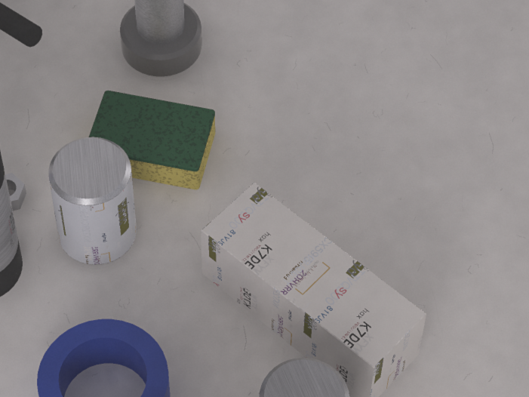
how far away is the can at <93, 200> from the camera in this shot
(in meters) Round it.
1.4 m.
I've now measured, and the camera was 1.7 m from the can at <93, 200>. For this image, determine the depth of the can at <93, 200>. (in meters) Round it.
1.7 m.
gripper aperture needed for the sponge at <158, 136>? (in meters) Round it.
0.1 m.
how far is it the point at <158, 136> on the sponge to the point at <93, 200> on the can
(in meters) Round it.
0.2 m.
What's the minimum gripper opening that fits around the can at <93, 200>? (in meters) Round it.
0.1 m.
